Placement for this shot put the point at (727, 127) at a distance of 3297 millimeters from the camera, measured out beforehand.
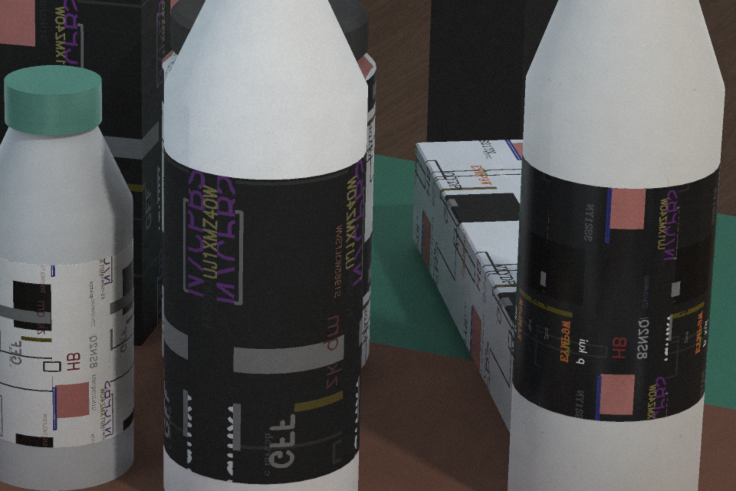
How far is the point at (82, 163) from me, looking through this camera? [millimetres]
about 835 millimeters
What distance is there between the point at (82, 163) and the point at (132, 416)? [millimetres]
about 80 millimeters
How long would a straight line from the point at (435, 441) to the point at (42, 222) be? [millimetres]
about 141 millimeters
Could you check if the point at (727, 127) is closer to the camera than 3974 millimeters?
yes
